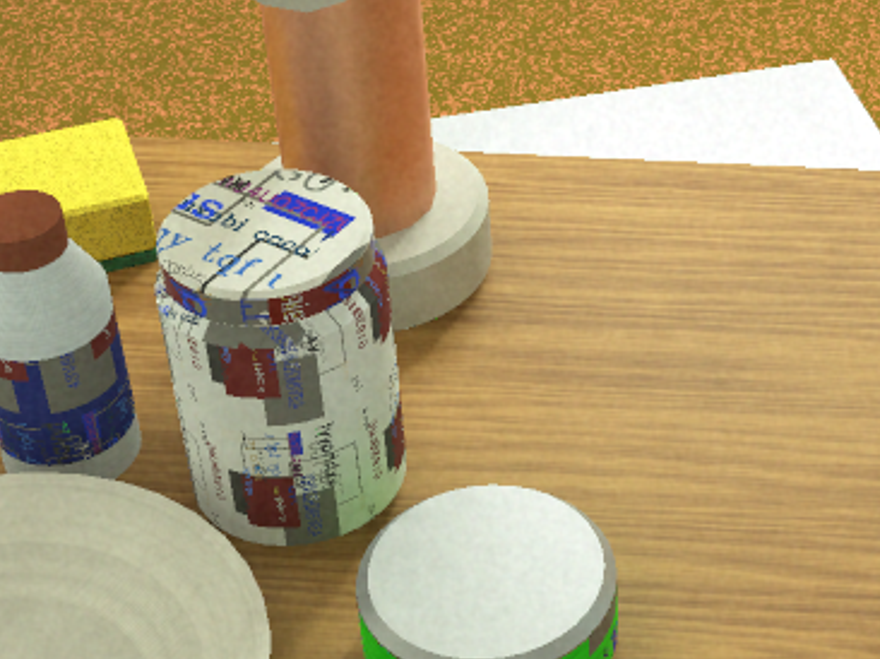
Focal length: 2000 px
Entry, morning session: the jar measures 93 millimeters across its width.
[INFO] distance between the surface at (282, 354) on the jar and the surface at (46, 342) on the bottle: 121 millimeters
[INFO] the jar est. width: 93 millimeters
